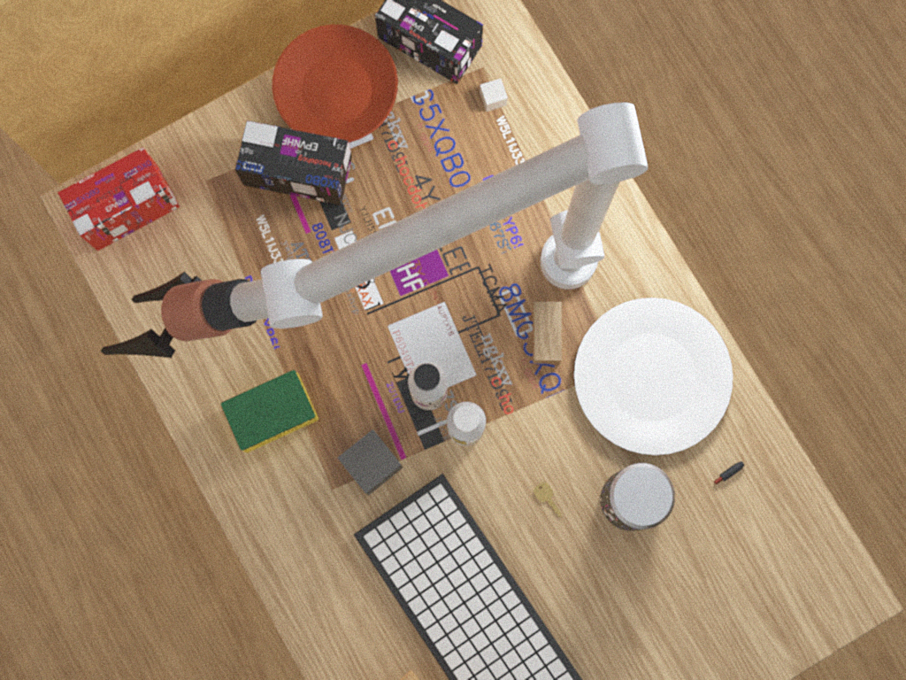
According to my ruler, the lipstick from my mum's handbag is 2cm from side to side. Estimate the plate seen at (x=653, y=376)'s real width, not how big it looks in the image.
Approx. 19cm
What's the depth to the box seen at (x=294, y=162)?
Approx. 158cm
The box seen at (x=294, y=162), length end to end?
Approx. 13cm
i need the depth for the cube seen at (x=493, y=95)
Approx. 163cm
